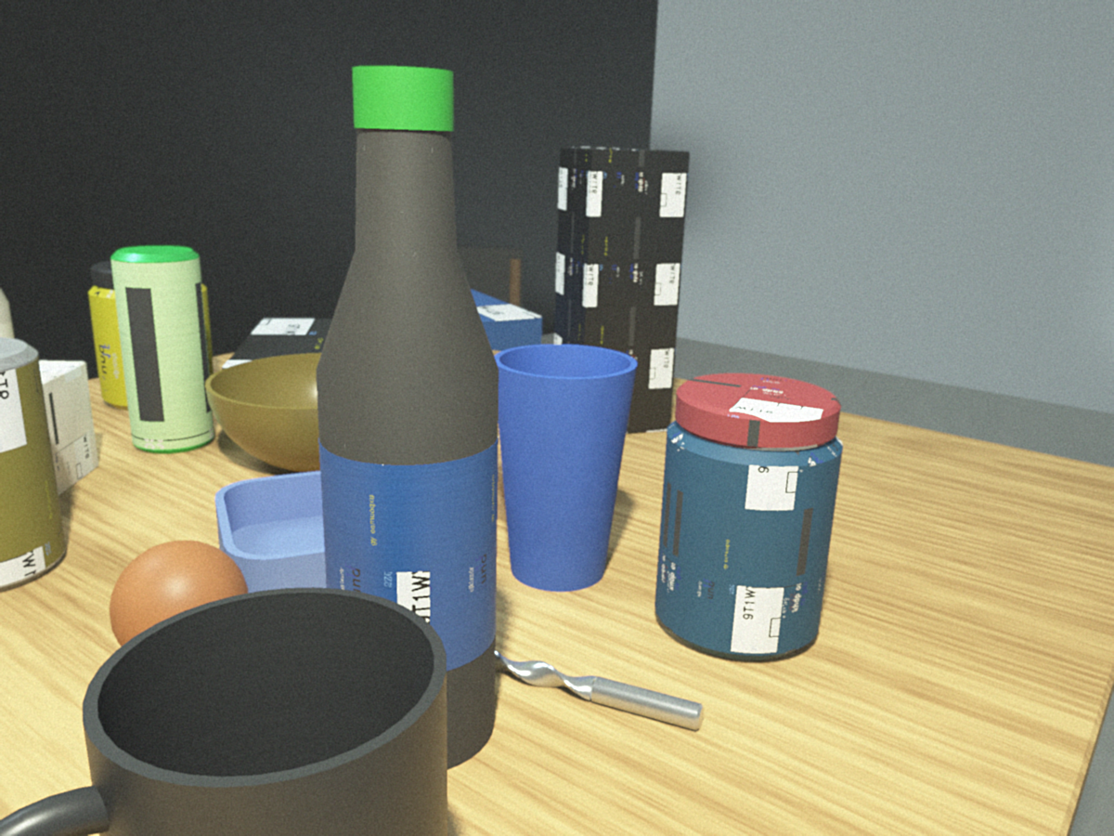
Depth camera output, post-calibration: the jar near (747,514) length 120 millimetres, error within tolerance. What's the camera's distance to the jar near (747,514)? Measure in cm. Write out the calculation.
Actual size = 12.0 cm (from the question)
Opposite edges: (735, 658), (760, 374)
Apparent size = √((760 - 735)² + (658 - 374)²) = 285 px
Focal length ≈ 900 px
Depth = focal length · actual size / apparent size = 900 · 12.0 / 285 = 37.9 cm
